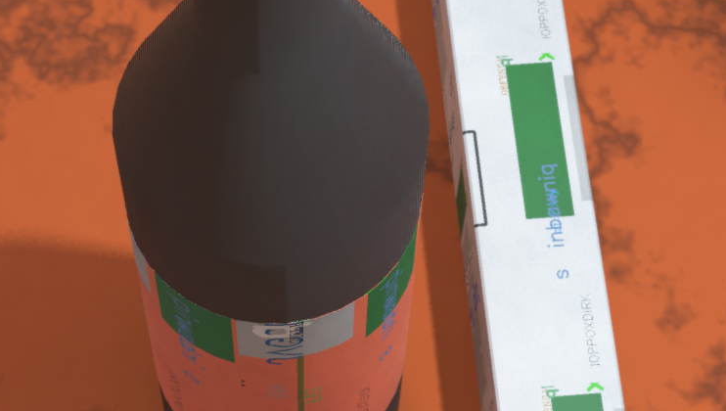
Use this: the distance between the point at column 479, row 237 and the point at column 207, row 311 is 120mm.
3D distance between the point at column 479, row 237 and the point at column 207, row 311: 120mm.
